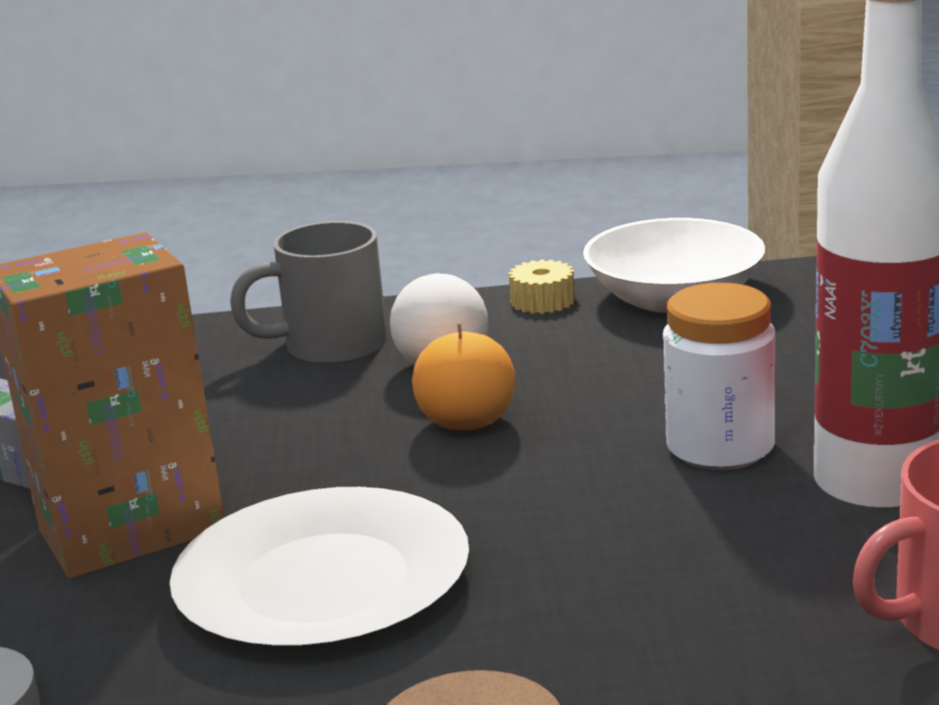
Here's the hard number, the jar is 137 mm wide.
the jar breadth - 137 mm
